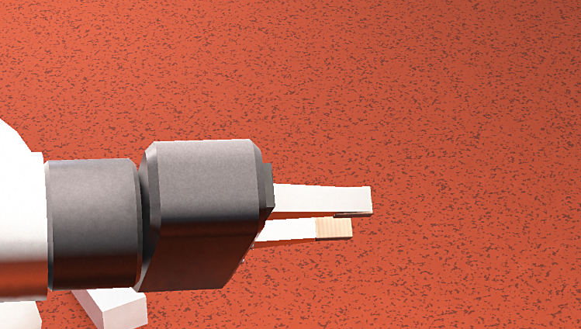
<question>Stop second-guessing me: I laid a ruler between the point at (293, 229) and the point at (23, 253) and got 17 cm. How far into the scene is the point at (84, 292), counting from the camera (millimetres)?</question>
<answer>1366 mm</answer>
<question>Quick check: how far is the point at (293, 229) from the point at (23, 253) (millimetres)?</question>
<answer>170 mm</answer>
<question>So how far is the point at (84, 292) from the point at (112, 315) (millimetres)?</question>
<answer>41 mm</answer>
